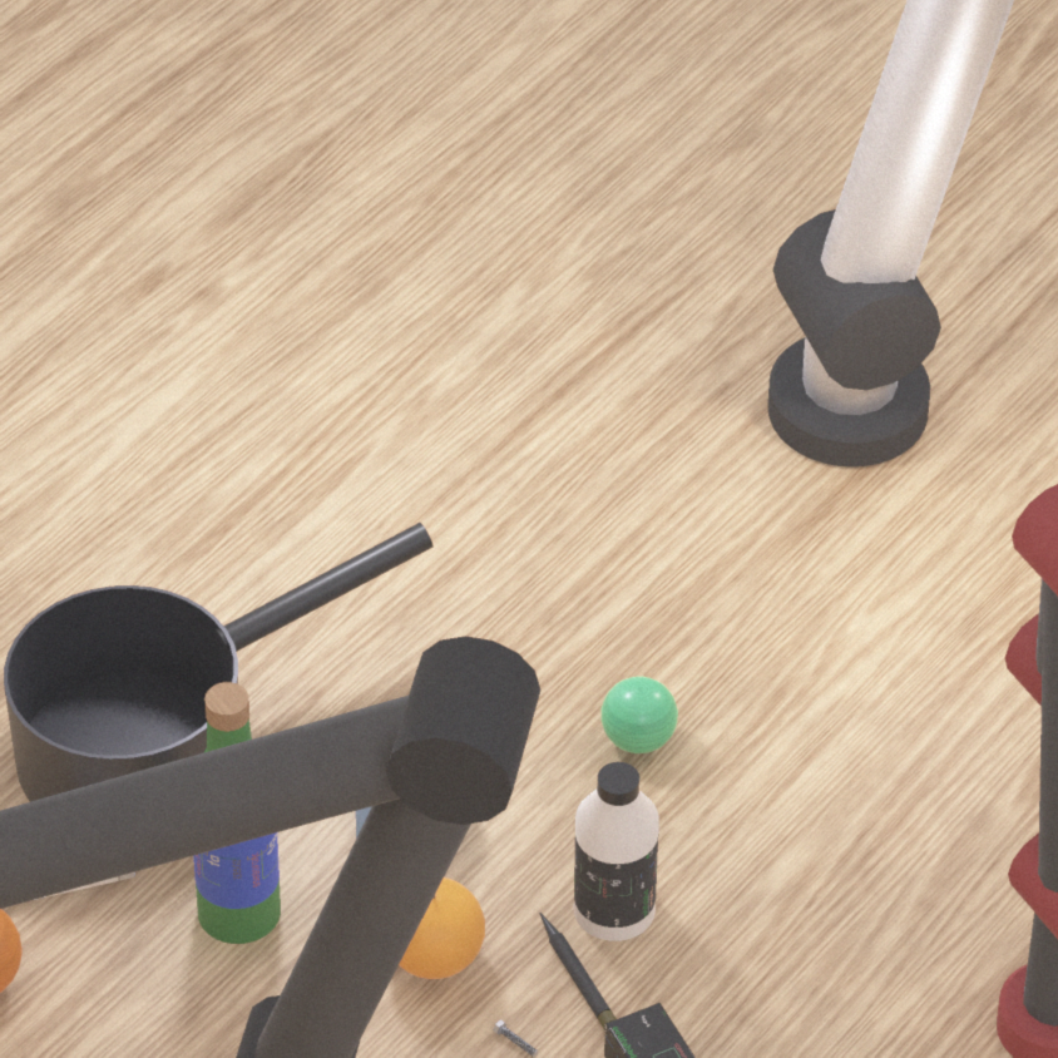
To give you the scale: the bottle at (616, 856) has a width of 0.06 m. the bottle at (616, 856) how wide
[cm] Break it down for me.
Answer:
True size = 6.0 cm (your figure)
Answer: 6.0 cm
